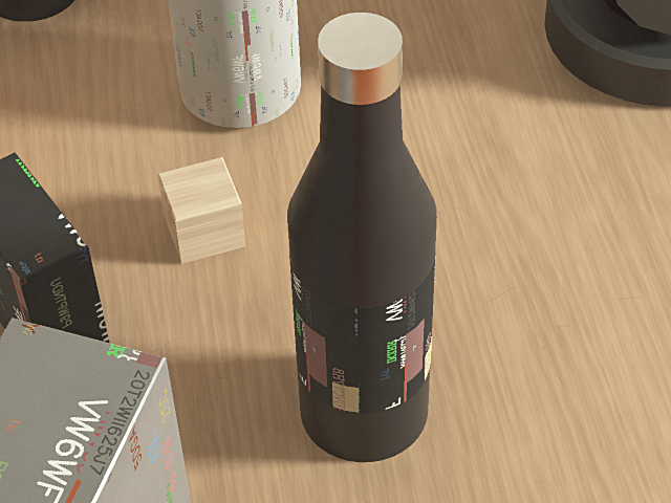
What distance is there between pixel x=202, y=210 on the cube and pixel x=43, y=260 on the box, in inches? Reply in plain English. About 4.4 in apart.
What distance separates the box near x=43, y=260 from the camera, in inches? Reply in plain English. 26.7 in, roughly.
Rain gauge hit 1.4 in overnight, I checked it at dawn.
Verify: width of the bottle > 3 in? nope
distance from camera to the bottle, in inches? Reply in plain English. It's about 23.7 in away.
